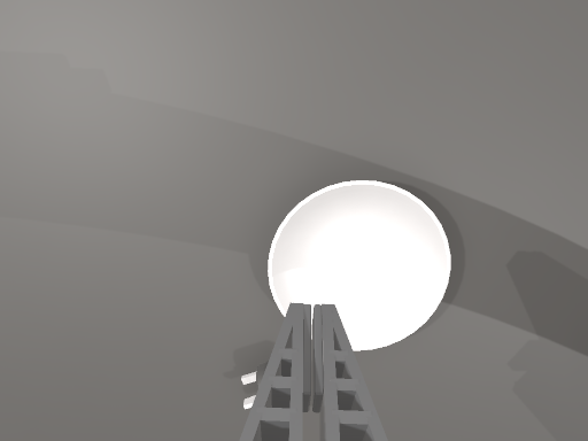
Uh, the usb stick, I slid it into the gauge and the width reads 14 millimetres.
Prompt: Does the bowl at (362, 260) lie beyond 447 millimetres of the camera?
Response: No.

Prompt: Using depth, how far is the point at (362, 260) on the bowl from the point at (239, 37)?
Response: 192 millimetres.

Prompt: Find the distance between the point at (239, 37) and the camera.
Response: 297 millimetres.

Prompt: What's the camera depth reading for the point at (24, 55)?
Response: 302 millimetres.

